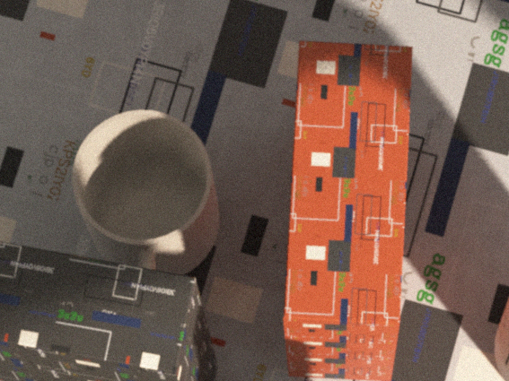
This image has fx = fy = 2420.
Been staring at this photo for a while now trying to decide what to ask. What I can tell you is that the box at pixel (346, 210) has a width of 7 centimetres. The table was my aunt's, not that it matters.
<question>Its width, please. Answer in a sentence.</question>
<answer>The span of the box at pixel (346, 210) from edge to edge is 7 centimetres.</answer>
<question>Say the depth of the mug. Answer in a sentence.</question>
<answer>The camera depth at the mug is 169 centimetres.</answer>
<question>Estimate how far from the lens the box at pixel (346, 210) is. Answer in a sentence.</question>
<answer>Seen from the camera, the box at pixel (346, 210) lies at a depth of 148 centimetres.</answer>
